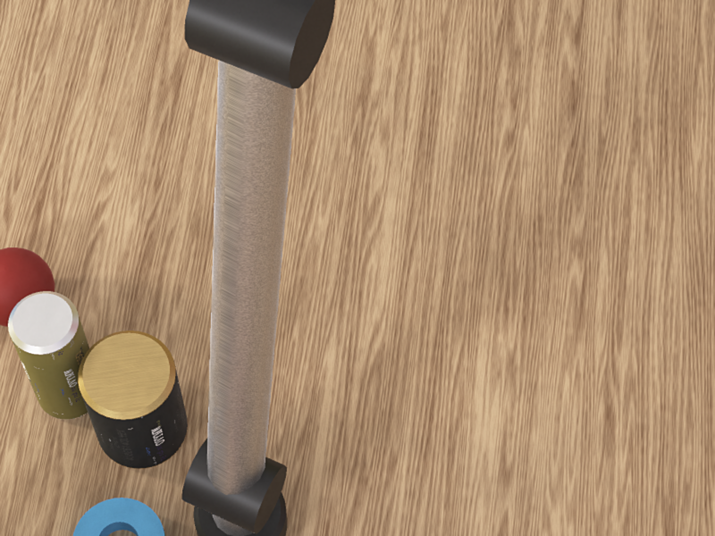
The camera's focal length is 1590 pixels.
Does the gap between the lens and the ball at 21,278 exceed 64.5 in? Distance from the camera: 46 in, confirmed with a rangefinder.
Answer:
No.
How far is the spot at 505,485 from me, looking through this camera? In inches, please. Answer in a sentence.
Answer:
The depth is 45.5 in.
